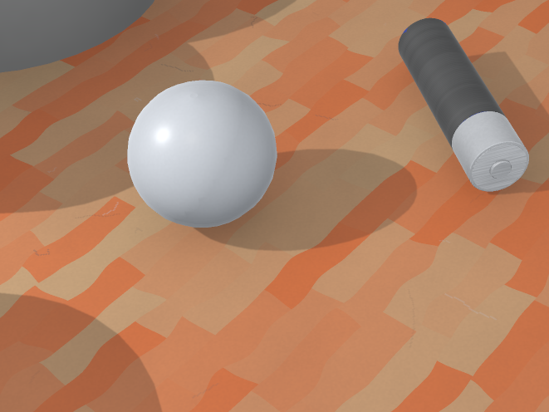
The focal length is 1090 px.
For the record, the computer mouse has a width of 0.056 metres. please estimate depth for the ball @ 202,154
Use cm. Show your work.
Real size: about 3.9 cm
Edge pixels: (127, 154), (276, 154)
Size in pixels = 276 - 127 = 149 px
Depth = focal length * real size / size in pixels = 1090 * 3.9 / 149 = 28.5 cm
